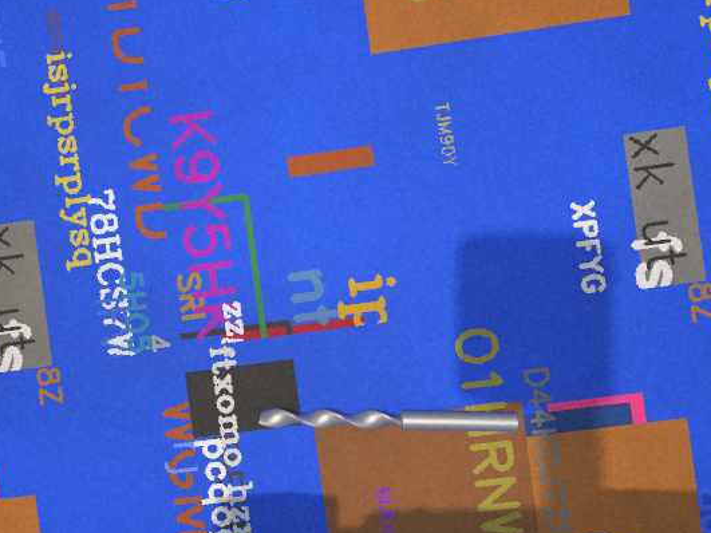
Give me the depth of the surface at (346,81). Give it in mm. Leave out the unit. 172
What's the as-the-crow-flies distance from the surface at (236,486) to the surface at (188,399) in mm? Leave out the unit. 27
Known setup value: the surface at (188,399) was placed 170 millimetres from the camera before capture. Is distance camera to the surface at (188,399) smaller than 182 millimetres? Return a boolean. True
